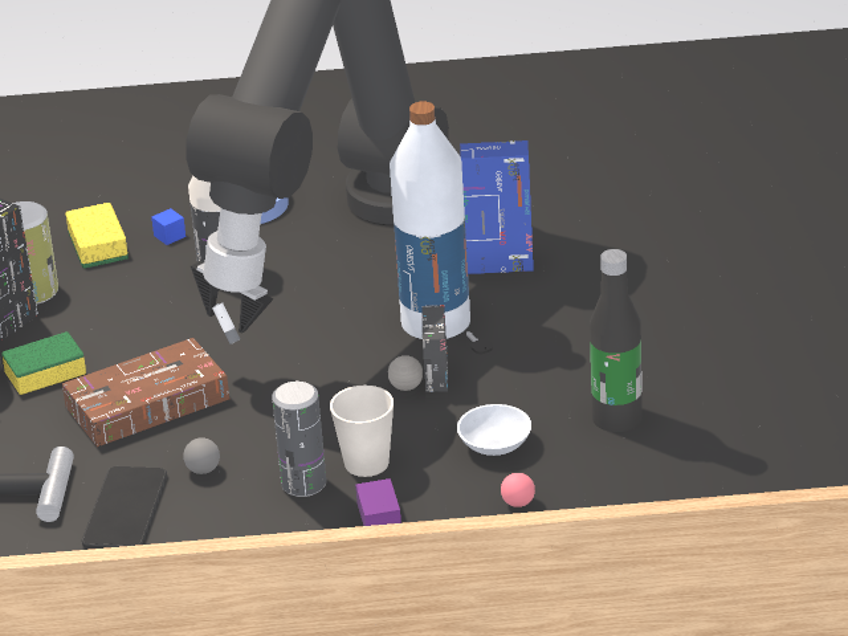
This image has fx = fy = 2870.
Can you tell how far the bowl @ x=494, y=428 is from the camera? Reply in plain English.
Along the camera's viewing axis, the bowl @ x=494, y=428 is 11.2 ft out.
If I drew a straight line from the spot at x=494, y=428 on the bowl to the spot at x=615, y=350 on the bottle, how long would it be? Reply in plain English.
The 3D distance between the spot at x=494, y=428 on the bowl and the spot at x=615, y=350 on the bottle comes to 0.6 ft.
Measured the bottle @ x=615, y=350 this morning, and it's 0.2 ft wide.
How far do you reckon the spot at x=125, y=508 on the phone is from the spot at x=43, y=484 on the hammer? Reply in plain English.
Measured in 3D, the distance from the spot at x=125, y=508 on the phone to the spot at x=43, y=484 on the hammer is 0.4 ft.
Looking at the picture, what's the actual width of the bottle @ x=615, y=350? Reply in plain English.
The physical width of the bottle @ x=615, y=350 comes out to 0.2 ft.
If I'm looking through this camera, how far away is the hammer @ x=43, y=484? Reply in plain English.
Measured from the camera, the hammer @ x=43, y=484 is 11.4 ft away.
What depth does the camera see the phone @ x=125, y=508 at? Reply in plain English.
The phone @ x=125, y=508 sits 11.3 ft from the camera.
